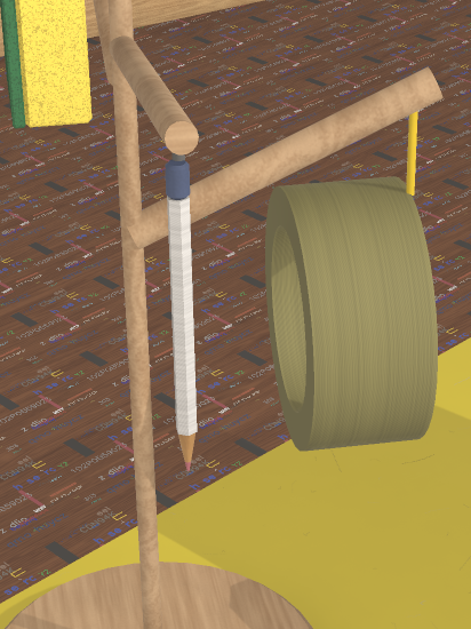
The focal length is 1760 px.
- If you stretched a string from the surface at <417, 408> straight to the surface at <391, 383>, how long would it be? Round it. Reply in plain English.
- Straight-line distance, the surface at <417, 408> to the surface at <391, 383>: 0.02 m.
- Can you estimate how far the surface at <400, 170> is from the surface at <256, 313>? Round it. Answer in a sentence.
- Going straight from the surface at <256, 313> to the surface at <400, 170> covers 0.57 m.
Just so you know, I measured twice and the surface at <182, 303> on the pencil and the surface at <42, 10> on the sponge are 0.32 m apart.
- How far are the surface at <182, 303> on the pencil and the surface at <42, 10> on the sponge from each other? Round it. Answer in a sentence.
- As the crow flies, the surface at <182, 303> on the pencil to the surface at <42, 10> on the sponge is 0.32 m.
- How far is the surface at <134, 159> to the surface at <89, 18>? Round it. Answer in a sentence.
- Between the surface at <134, 159> and the surface at <89, 18>, the distance is 3.14 m.
